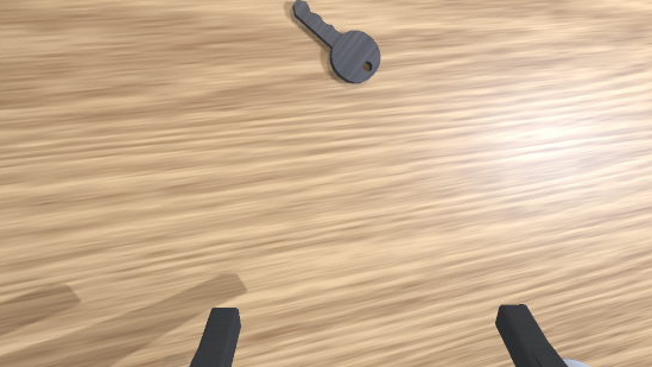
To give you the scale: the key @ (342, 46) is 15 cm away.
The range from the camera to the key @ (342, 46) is 15 cm.
